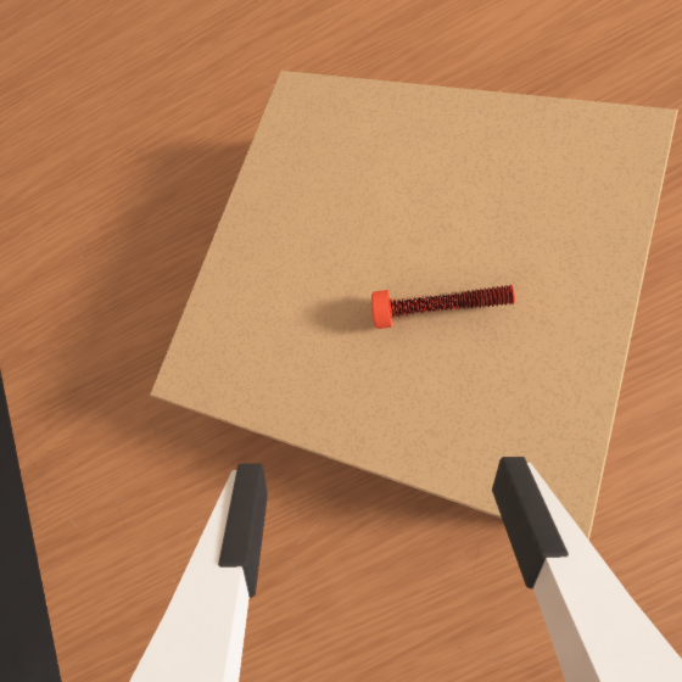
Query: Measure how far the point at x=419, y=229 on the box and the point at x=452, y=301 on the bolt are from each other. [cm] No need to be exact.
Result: 4 centimetres
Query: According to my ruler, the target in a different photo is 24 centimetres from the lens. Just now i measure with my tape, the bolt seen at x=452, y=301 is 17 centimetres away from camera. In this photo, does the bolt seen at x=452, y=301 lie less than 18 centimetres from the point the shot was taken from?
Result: yep
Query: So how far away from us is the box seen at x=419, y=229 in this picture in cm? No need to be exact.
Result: 19 centimetres
